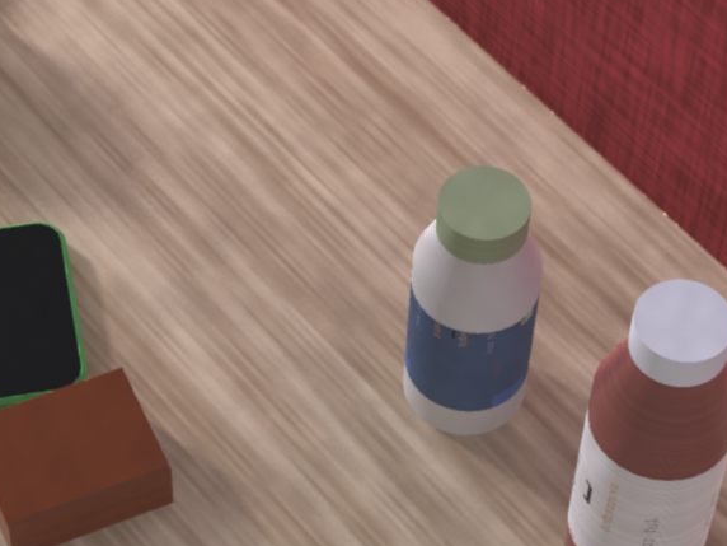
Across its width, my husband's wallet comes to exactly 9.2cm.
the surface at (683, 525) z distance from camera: 81.5cm
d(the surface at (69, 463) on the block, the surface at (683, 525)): 20.3cm
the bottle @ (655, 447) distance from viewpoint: 77.8cm
